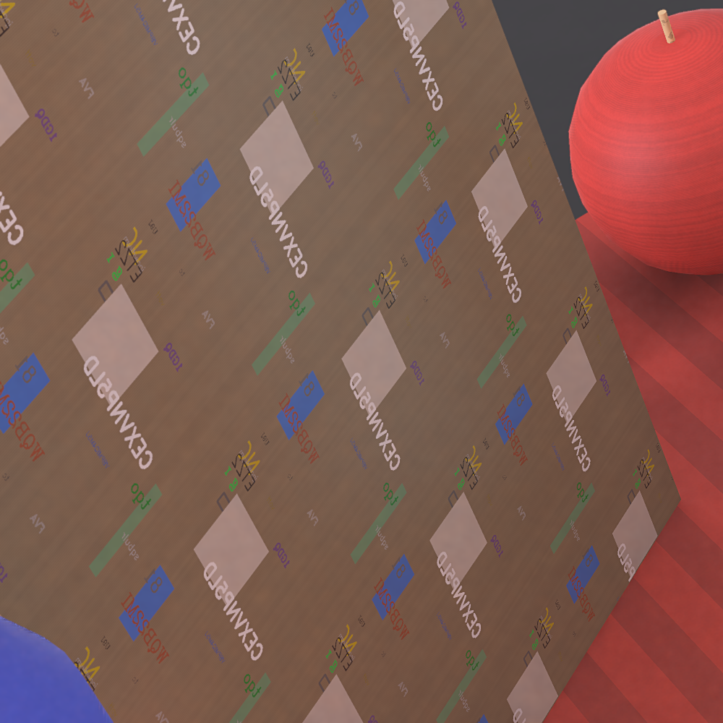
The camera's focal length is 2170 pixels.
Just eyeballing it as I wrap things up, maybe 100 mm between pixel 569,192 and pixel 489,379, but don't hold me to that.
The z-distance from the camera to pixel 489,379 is 523 mm.
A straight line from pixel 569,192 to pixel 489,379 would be 1681 mm long.
